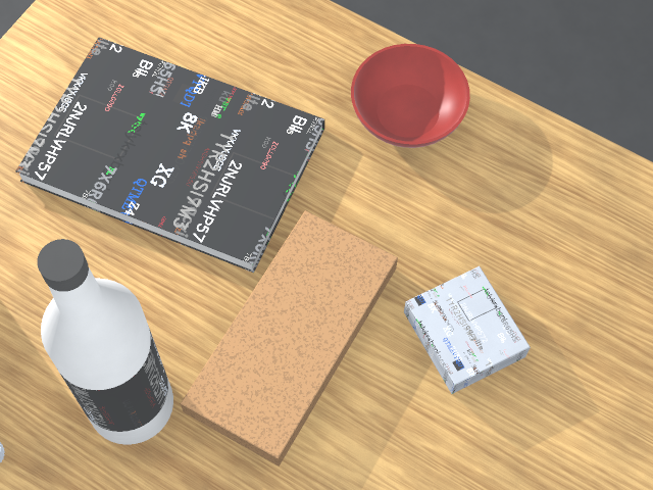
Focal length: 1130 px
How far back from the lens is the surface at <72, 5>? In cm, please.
118.8 cm.

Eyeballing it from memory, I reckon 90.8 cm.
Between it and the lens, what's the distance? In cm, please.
118.8 cm.

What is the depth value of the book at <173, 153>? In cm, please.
108.9 cm.

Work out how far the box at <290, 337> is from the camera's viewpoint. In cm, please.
100.1 cm.

